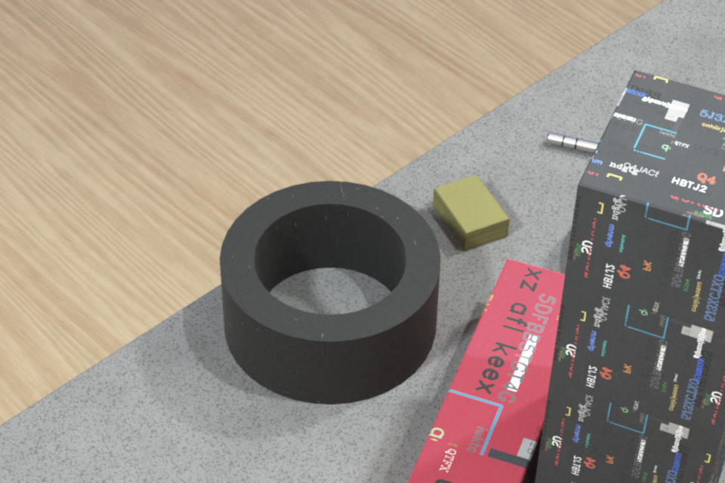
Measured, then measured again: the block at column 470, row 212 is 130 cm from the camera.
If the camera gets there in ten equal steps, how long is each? That comes to 13 cm.
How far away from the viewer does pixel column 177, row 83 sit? It's 332.3 cm away.
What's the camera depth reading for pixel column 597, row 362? That's 98.5 cm.
